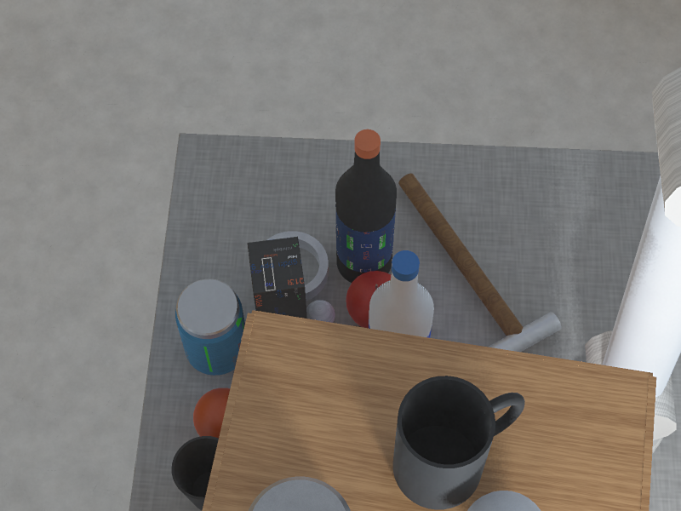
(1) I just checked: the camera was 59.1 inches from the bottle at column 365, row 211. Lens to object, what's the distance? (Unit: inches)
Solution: 59.1 inches
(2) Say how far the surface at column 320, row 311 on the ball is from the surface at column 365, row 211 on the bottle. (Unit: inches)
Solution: 6.9 inches
